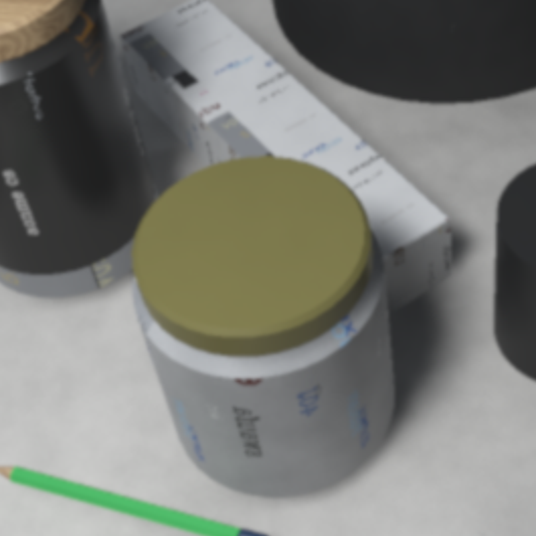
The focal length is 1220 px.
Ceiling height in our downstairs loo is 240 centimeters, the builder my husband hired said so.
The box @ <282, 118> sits 54.7 centimeters from the camera.
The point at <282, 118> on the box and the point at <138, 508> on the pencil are 18.7 centimeters apart.
